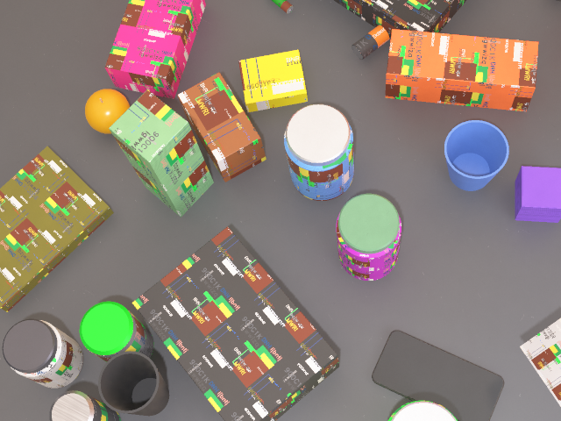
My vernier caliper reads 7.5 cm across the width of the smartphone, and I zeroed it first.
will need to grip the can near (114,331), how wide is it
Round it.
I'd say 6 cm.
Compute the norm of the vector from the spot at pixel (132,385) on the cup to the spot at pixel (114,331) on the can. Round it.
About 12 cm.
